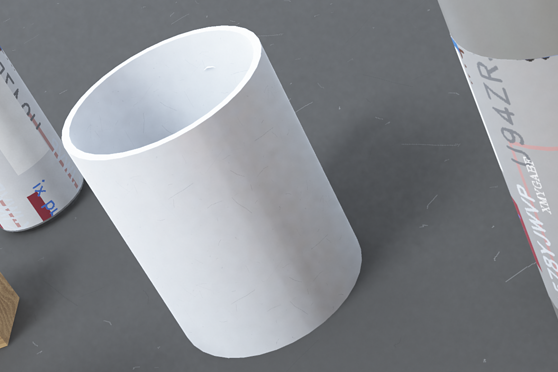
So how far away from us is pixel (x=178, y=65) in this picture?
Depth: 17.3 inches.

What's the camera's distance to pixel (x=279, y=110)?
Somewhere near 15.5 inches.

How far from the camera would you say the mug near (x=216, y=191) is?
Somewhere near 15 inches.

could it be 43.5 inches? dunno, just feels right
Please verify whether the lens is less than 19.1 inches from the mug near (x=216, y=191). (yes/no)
Yes.

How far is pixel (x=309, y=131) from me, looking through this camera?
Depth: 21.3 inches.

